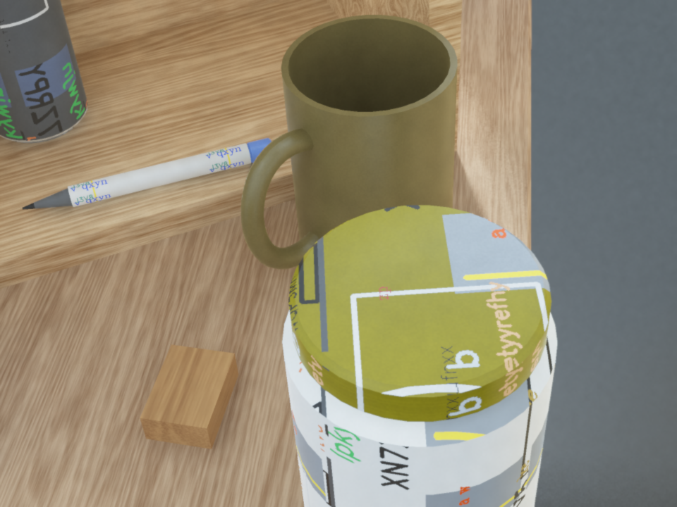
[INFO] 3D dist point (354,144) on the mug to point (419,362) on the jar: 16.4 centimeters
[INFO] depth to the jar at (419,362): 28.8 centimeters
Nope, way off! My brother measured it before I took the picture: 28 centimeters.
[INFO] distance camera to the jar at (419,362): 28 centimeters
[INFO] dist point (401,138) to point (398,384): 16.6 centimeters
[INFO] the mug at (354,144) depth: 42.1 centimeters
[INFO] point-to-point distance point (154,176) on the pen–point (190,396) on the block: 13 centimeters
